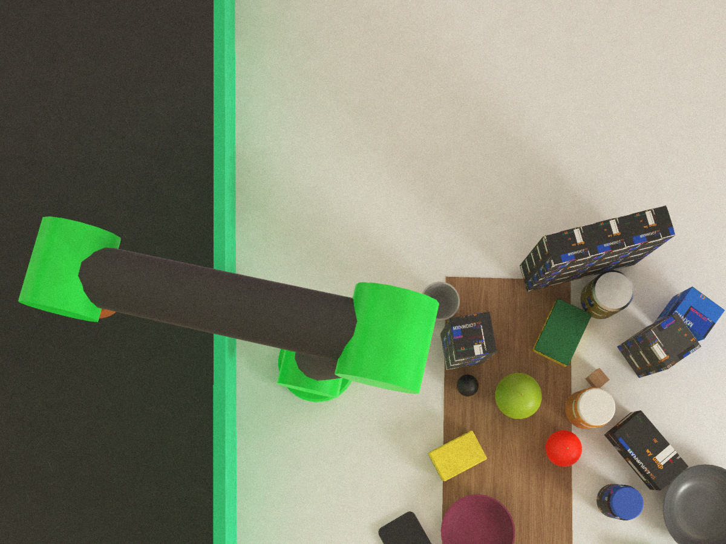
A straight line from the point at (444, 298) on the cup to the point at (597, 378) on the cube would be 0.31 metres long.
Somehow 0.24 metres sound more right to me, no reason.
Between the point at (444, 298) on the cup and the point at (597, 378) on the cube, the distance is 0.31 metres.
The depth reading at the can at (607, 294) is 1.86 metres.
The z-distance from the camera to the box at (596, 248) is 1.71 metres.
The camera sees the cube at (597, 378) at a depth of 1.91 metres.
